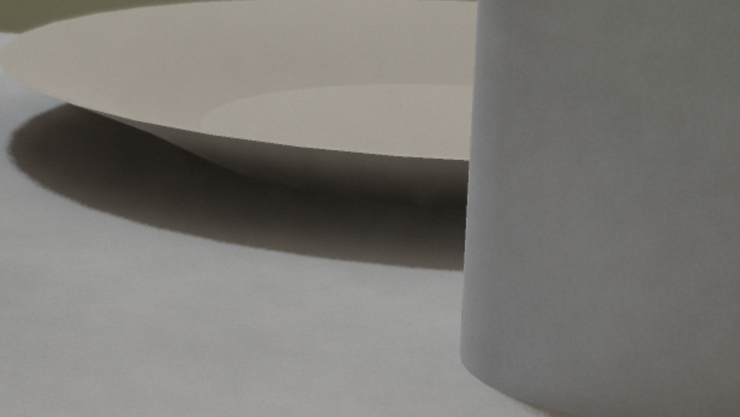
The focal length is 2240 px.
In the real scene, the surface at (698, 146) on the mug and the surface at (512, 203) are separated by 4 centimetres, point to point.
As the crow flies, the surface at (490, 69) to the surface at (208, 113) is 24 centimetres.
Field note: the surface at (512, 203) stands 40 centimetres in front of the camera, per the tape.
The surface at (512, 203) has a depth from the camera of 40 centimetres.
